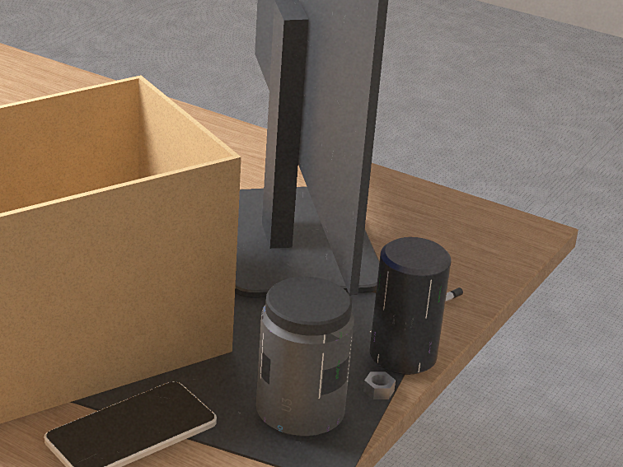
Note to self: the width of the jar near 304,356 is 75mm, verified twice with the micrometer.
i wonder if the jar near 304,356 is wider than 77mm no
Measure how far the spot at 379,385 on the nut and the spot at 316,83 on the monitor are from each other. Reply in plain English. Measured in 3D, the distance from the spot at 379,385 on the nut to the spot at 316,83 on the monitor is 284mm.
